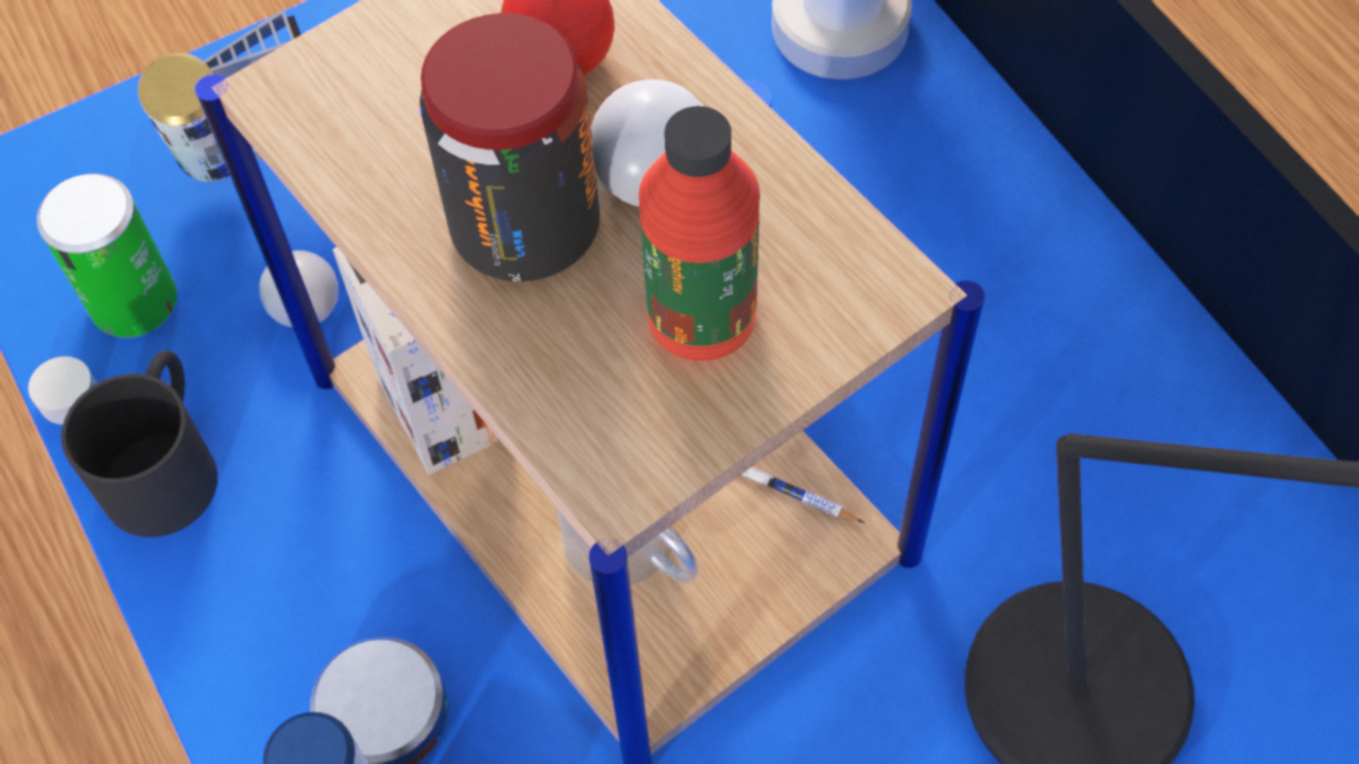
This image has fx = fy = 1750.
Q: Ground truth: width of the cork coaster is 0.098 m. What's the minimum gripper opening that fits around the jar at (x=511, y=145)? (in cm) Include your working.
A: Depth: about 84.7 cm
Edges: (431, 156), (592, 138)
Apparent size = sqrt((592 - 431)^2 + (156 - 138)^2) = 162 px
True size = depth * apparent size / focal length = 84.7 * 162 / 1750 = 7.8 cm
